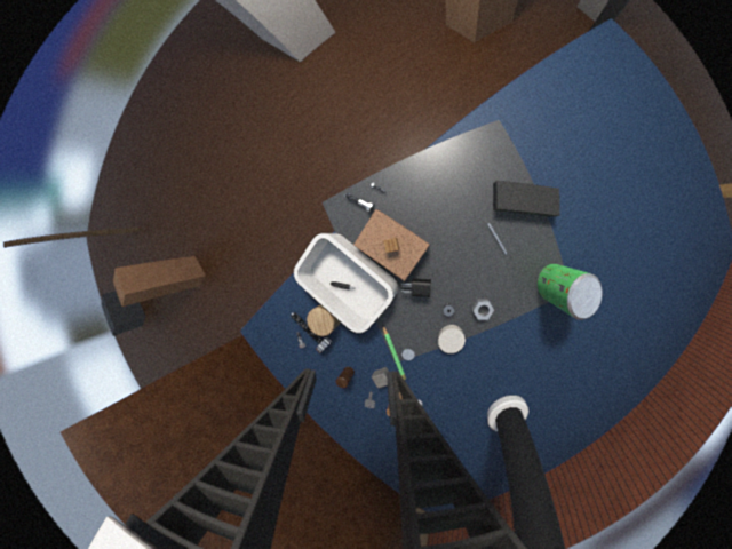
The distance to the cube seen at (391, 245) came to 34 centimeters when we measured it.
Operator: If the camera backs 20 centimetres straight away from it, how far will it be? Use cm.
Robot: 54 centimetres.
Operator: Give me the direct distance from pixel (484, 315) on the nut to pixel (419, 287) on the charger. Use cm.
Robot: 11.8 centimetres.
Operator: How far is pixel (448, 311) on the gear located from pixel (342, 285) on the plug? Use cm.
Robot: 18 centimetres.
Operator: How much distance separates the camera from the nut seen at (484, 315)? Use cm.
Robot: 36 centimetres.
